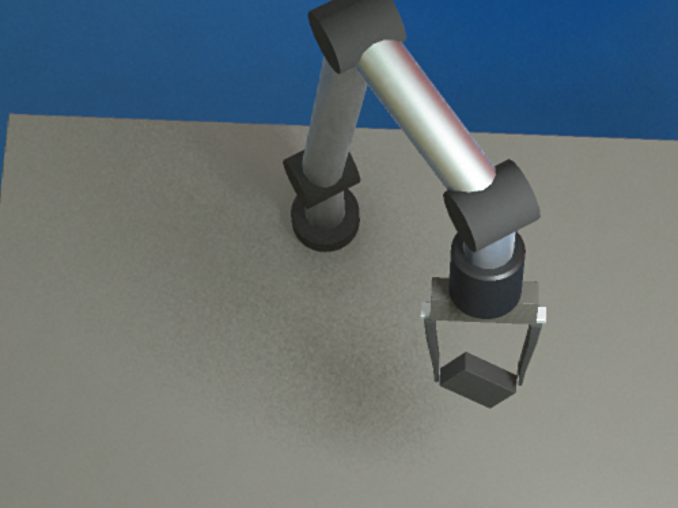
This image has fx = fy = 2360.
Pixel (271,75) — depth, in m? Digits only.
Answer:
3.85
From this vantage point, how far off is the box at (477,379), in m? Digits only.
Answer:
2.49
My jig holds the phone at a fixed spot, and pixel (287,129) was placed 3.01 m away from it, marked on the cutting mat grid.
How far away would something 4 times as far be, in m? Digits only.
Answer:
12.04
